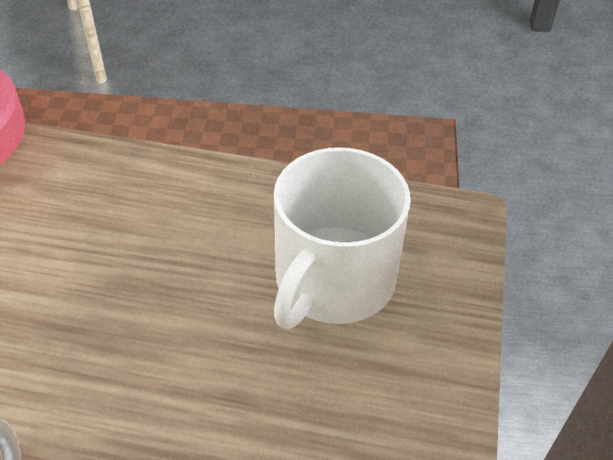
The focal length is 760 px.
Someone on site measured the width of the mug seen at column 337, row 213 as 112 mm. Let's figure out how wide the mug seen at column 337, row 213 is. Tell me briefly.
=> 112 mm wide.
